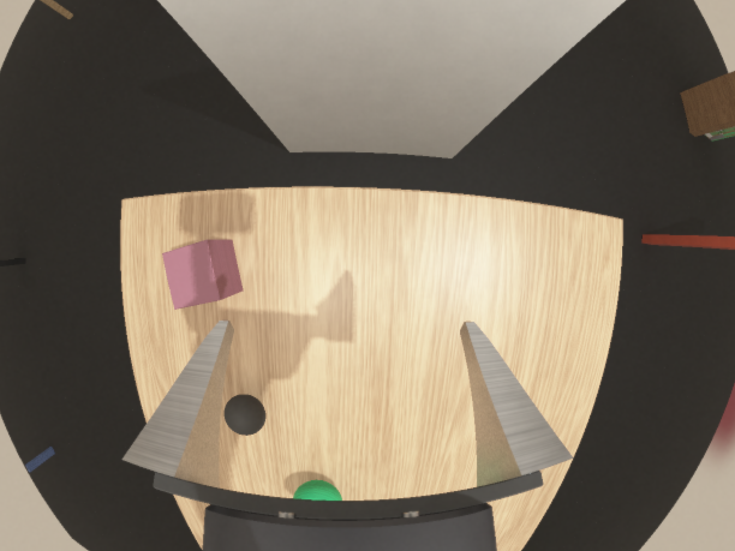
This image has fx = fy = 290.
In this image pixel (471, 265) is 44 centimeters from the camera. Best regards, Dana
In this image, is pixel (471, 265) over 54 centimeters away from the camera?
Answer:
no
